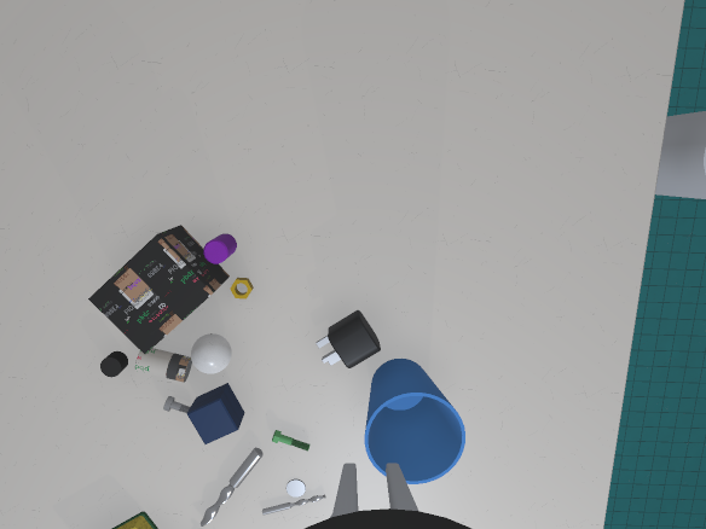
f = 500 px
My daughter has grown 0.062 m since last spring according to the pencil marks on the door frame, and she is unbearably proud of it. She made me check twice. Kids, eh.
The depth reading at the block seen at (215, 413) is 0.488 m.
